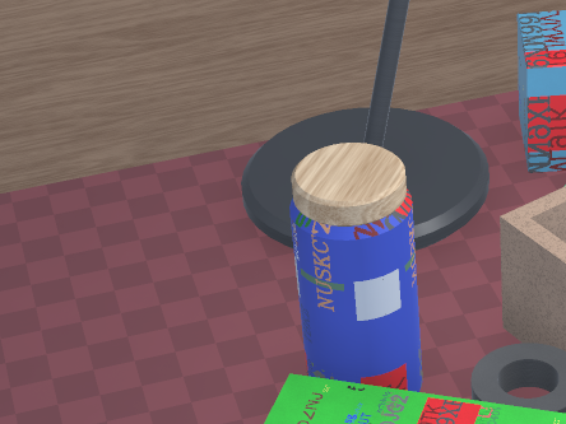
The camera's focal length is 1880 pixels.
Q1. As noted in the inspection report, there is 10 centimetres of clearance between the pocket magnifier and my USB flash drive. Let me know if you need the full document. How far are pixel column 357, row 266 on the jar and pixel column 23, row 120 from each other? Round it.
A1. Around 63 centimetres, point to point.

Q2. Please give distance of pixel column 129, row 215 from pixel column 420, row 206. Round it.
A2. roughly 18 centimetres

